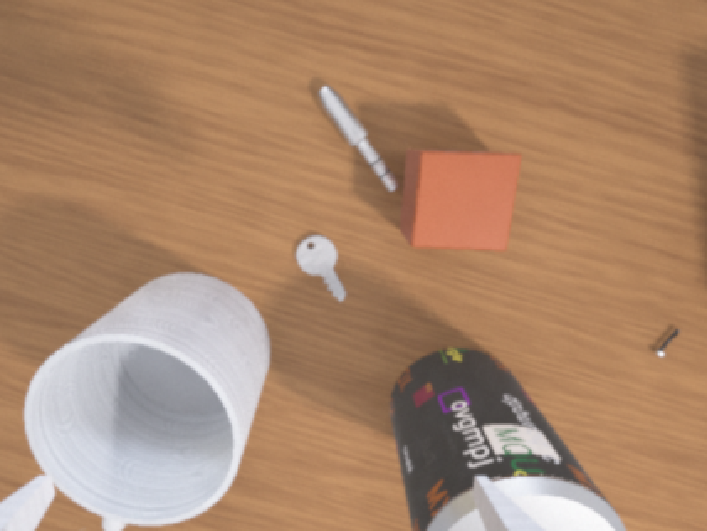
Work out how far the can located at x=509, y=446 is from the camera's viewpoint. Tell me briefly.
The depth is 179 millimetres.

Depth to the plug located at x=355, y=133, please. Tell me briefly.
The camera is 222 millimetres from the plug located at x=355, y=133.

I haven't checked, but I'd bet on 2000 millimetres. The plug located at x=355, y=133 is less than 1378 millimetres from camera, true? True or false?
True.

